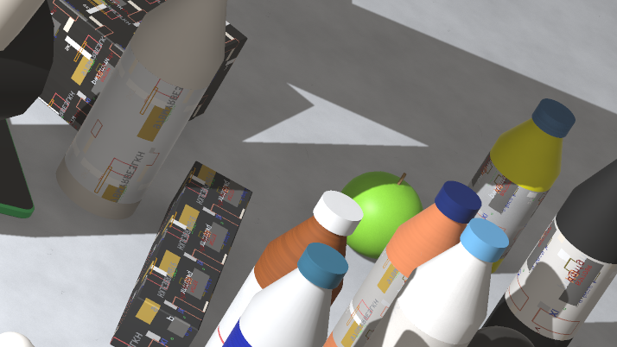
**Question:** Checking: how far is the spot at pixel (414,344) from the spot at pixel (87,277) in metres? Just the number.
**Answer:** 0.23

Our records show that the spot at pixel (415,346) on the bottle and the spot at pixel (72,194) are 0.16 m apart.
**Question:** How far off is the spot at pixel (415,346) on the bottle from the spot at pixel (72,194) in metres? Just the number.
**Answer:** 0.16

